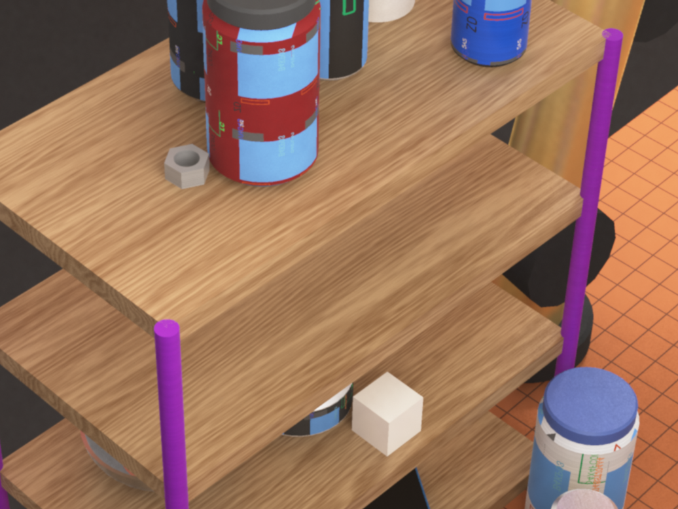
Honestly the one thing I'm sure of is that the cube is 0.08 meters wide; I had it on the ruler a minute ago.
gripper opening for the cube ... 0.08 meters.
